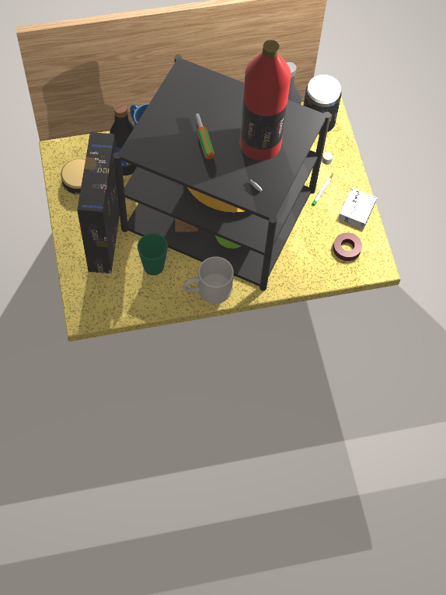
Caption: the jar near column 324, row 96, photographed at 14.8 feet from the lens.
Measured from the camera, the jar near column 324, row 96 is 14.8 feet away.
